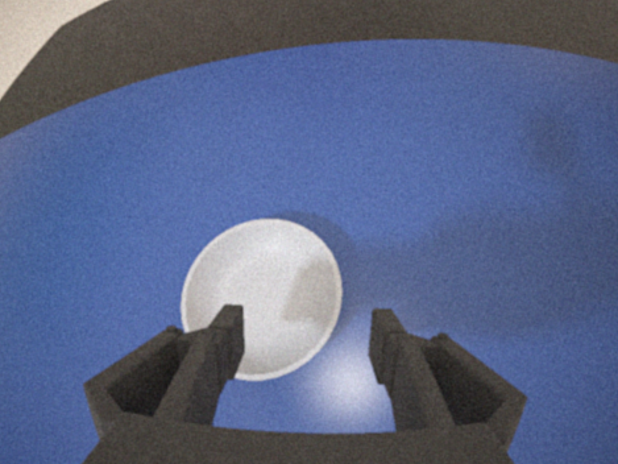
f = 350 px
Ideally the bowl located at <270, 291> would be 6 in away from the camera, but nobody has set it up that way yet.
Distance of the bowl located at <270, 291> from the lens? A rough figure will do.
approximately 8 in
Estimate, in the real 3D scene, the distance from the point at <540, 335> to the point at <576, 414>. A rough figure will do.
approximately 2 in
